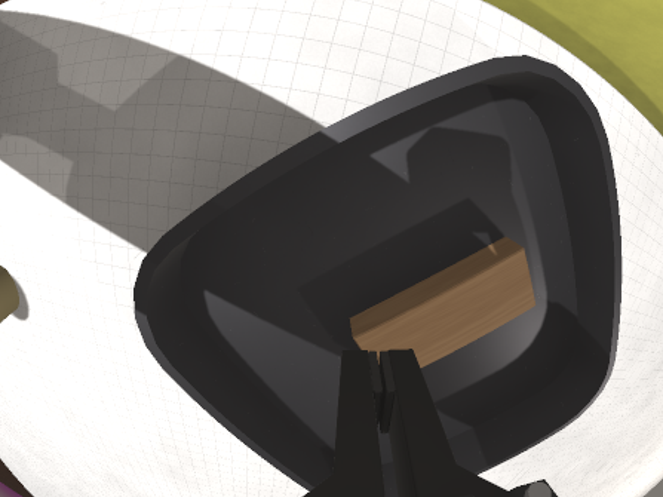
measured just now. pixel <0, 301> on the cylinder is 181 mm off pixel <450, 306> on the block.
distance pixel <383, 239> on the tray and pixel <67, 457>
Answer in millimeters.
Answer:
268 mm.
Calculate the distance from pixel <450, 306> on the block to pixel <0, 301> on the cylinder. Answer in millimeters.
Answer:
181 mm.
